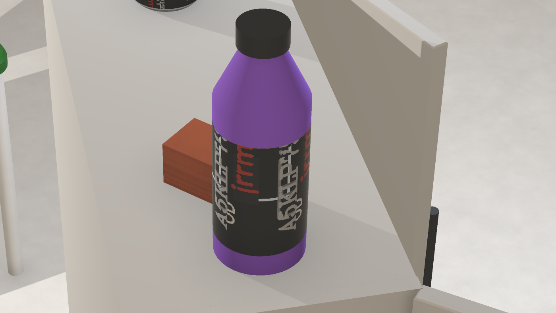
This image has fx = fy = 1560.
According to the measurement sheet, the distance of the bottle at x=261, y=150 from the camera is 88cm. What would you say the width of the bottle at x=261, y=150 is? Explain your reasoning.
Depth: about 88.0 cm (from the question)
Opposite edges: (212, 142), (310, 142)
Size in the image = 310 - 212 = 98 px
True size = depth * size in the image / focal length = 88.0 * 98 / 1560 = 5.5 cm
